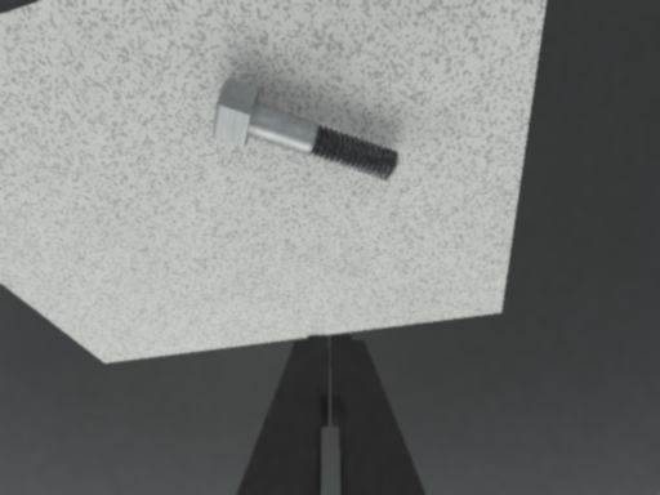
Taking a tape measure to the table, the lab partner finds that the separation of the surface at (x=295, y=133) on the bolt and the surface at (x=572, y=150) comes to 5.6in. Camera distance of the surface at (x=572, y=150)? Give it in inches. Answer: 7.2in.
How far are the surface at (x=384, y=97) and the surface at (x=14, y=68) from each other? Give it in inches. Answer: 6.5in.
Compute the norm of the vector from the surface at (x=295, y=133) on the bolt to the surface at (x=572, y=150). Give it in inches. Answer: 5.6in.
